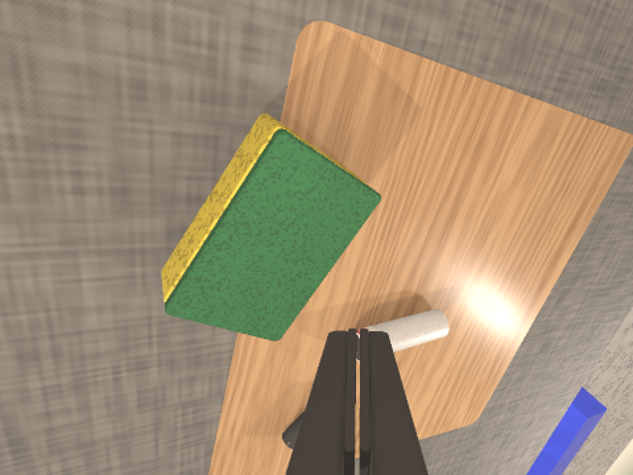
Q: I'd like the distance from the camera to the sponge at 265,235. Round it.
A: roughly 17 cm
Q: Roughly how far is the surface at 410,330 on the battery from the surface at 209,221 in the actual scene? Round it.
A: roughly 16 cm
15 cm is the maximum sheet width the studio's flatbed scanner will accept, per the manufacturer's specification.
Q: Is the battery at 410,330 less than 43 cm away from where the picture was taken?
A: yes
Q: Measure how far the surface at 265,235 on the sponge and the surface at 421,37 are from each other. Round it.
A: roughly 12 cm
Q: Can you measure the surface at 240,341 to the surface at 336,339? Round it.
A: roughly 15 cm
